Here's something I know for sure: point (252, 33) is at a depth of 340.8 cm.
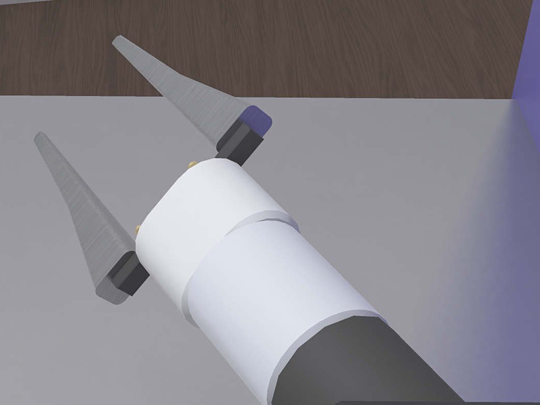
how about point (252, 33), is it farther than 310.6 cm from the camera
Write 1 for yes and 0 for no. 1
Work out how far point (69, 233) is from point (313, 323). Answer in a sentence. Measured in 3D, the distance from point (69, 233) to point (313, 323) is 60.7 cm.
